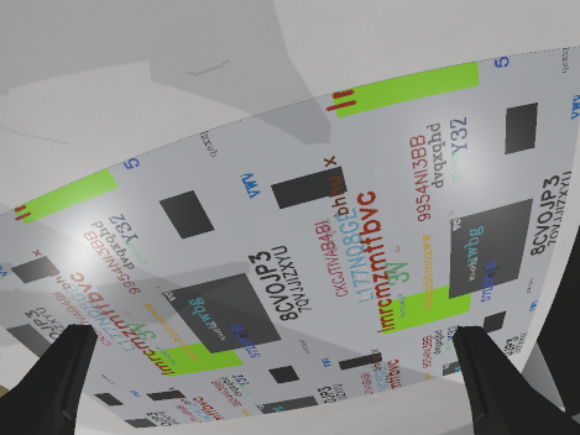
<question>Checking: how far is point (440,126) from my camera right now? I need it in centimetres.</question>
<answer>12.8 centimetres.</answer>
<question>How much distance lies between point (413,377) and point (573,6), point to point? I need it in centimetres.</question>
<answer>22.7 centimetres.</answer>
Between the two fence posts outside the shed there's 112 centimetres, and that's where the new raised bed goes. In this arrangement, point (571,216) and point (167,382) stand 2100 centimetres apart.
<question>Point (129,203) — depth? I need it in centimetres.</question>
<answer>13.8 centimetres.</answer>
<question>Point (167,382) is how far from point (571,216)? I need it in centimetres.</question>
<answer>2100 centimetres can't be right. It looks like about 24.2 centimetres.</answer>
